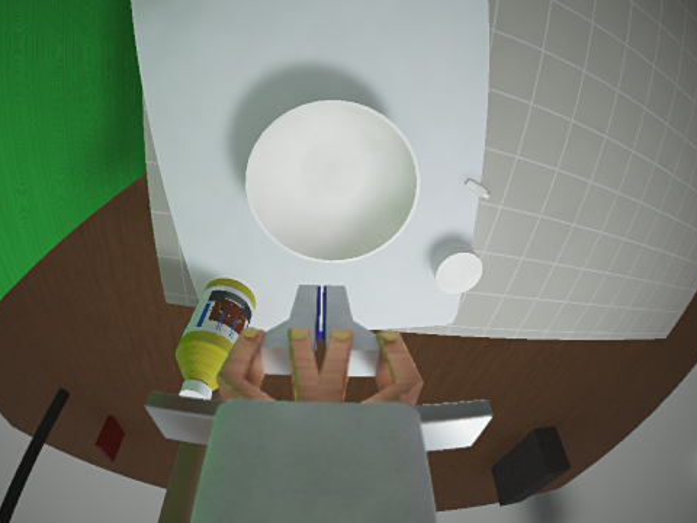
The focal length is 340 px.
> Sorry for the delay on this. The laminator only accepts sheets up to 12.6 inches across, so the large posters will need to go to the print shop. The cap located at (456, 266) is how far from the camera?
Close to 13.9 inches.
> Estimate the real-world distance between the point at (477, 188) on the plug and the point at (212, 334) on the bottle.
12.1 inches
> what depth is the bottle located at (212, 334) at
Approximately 12.1 inches.
